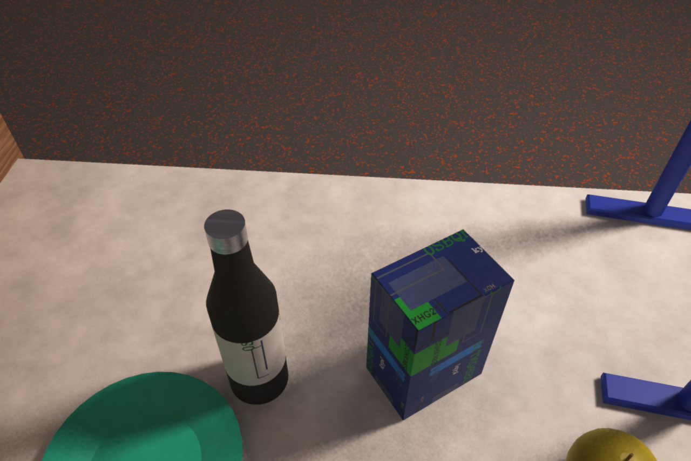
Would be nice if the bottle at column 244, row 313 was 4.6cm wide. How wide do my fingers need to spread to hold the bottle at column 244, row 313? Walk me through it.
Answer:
Distance from the camera ≈ 47.8 cm
Edges: (208, 312), (277, 301)
Size in pixels = √((277 − 208)² + (312 − 301)²) = 70 px
Focal length ≈ 570 px
True size = distance from the camera × size in pixels ÷ focal length = 47.8 × 70 ÷ 570 = 5.9 cm
